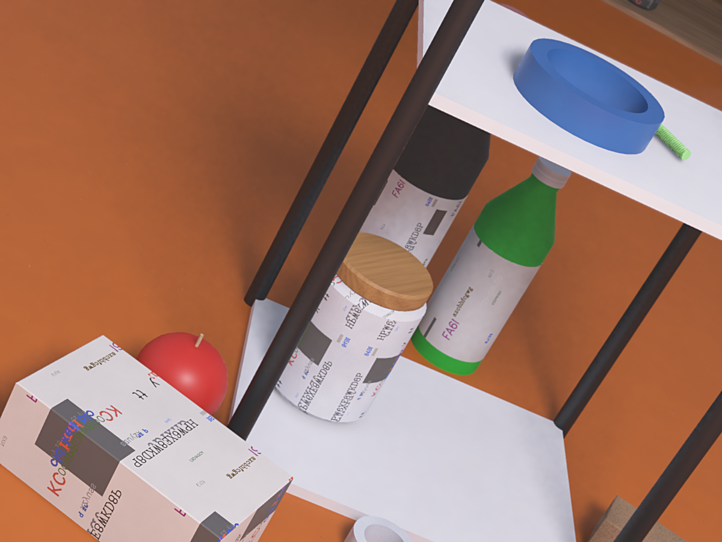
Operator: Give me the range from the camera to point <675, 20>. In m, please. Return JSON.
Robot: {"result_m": 2.615}
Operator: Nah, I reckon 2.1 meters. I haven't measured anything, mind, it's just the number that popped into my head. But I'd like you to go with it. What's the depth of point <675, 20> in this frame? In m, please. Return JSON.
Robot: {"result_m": 2.615}
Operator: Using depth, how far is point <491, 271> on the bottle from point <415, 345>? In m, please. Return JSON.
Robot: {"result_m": 0.104}
